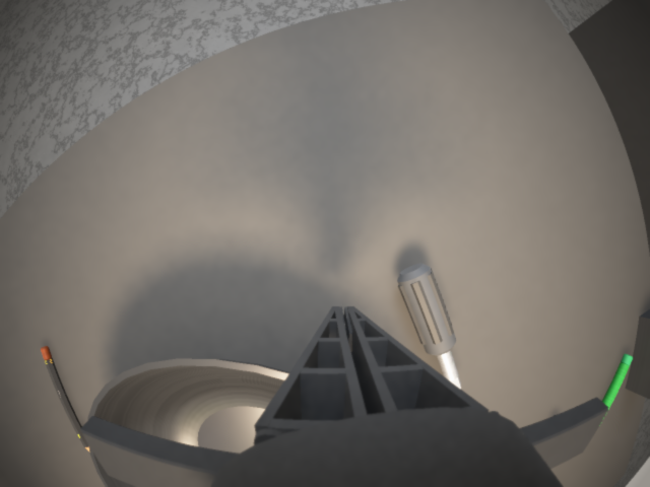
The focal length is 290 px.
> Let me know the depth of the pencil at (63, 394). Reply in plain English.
Around 136 mm.
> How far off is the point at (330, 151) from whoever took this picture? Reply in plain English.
About 153 mm from the camera.
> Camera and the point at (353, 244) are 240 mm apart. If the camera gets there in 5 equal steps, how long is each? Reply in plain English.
Going by the figure you gave, it's 48 mm.
